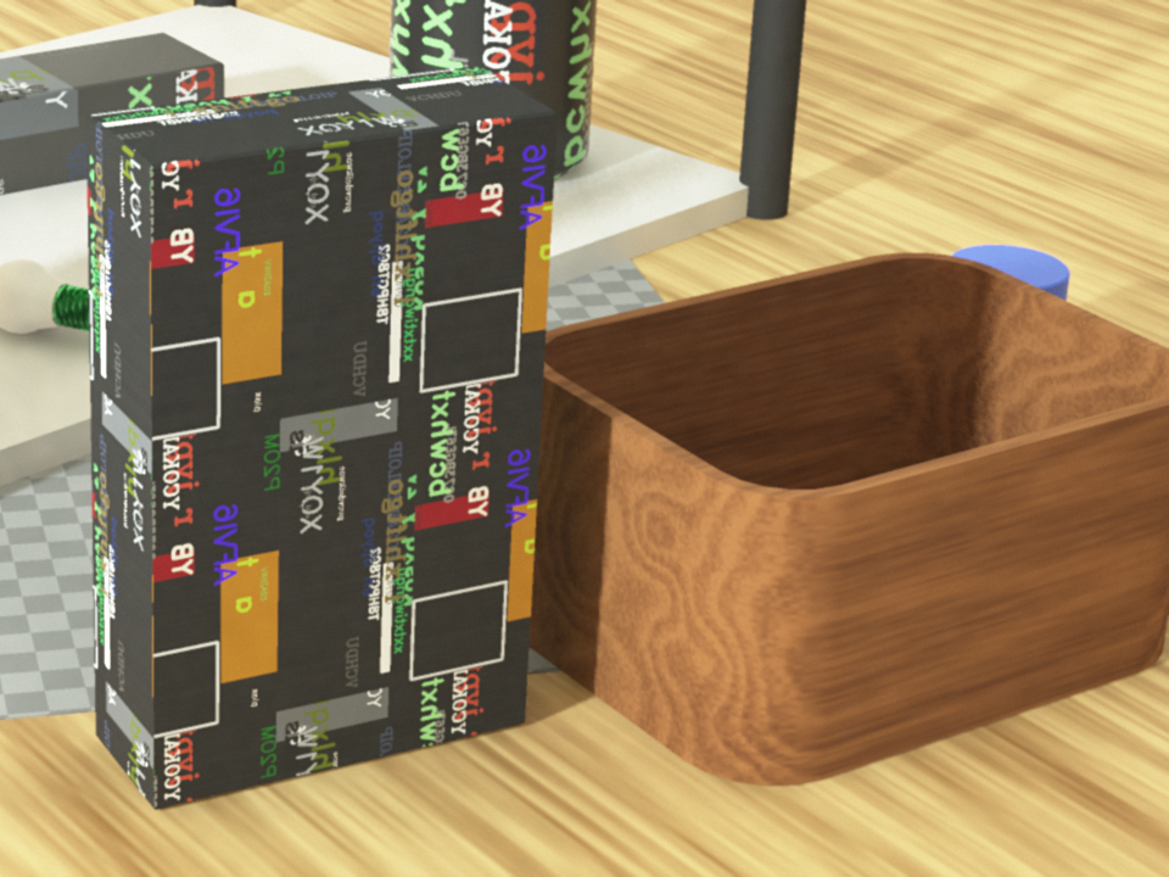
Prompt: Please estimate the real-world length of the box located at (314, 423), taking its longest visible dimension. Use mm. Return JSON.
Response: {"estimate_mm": 171}

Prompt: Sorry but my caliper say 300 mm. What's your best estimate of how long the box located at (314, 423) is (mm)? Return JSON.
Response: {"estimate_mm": 300}

